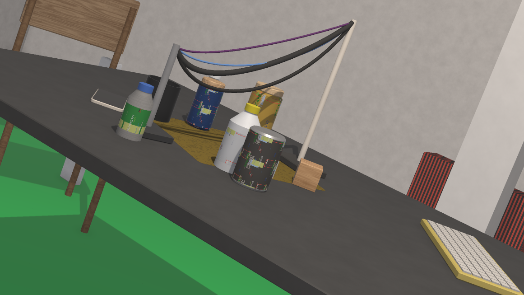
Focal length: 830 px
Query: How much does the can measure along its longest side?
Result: ~0.12m
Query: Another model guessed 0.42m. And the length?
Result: ~0.12m
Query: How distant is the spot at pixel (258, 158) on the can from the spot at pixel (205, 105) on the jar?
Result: ~0.42m
